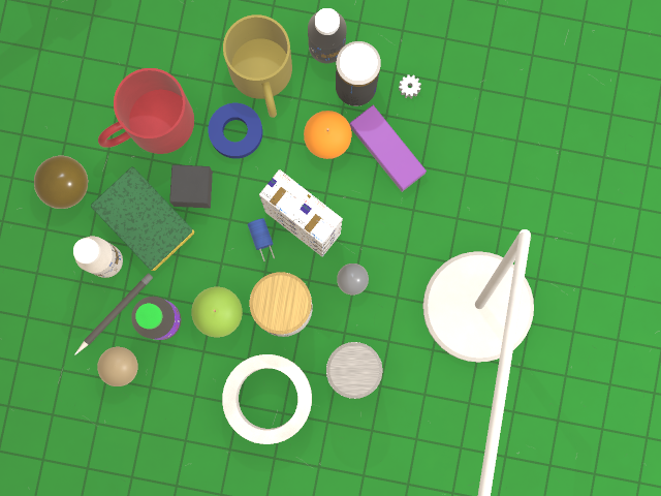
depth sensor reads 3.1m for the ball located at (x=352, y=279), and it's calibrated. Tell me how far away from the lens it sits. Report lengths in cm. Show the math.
Distance from the camera: about 310.0 cm (your figure)
Answer: 310.0 cm
